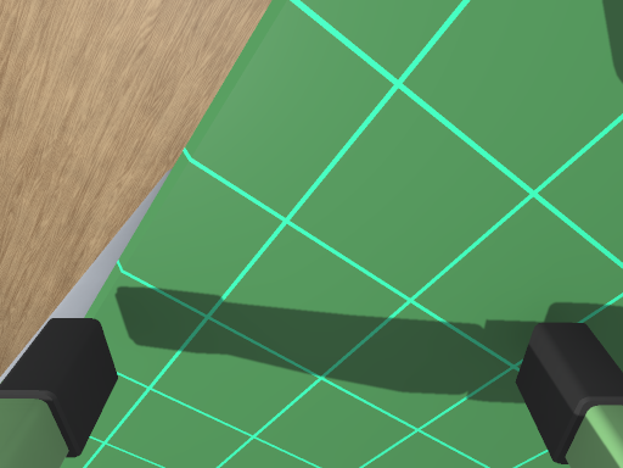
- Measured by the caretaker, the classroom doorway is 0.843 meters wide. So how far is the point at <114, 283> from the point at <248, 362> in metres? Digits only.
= 0.037
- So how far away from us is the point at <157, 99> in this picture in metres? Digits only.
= 0.785
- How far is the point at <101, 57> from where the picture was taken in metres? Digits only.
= 0.752
